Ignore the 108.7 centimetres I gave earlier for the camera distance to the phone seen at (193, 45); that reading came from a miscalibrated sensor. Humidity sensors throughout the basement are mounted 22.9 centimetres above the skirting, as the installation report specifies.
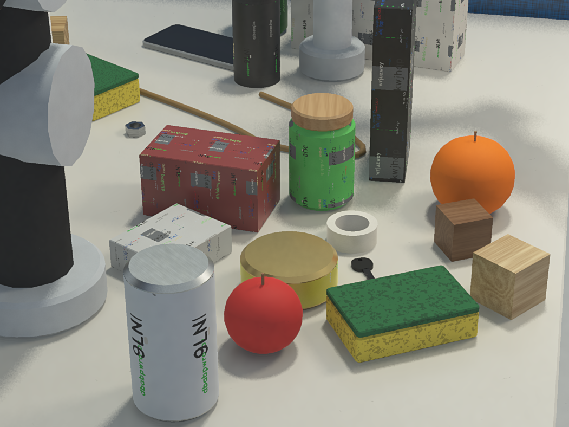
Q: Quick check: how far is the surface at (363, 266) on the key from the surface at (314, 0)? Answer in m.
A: 0.461 meters
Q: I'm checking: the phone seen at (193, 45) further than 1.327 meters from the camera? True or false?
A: true
